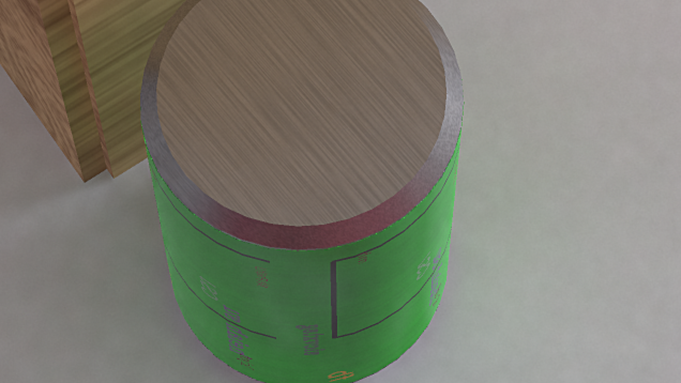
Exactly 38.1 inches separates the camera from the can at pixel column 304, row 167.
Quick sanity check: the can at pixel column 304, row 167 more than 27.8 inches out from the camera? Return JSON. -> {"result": true}
